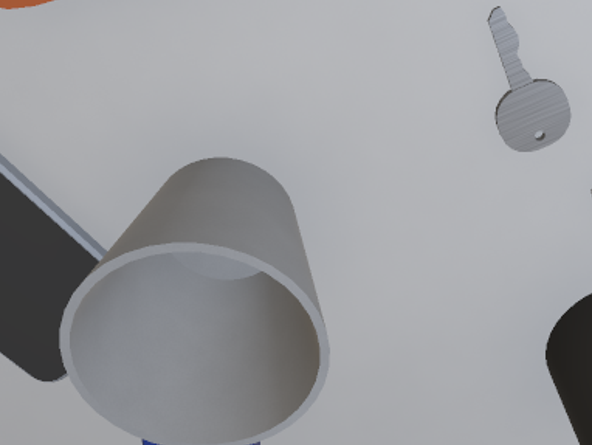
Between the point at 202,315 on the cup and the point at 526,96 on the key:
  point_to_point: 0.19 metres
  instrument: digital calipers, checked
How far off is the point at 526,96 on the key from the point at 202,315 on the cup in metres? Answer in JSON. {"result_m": 0.19}
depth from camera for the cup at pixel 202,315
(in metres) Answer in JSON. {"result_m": 0.36}
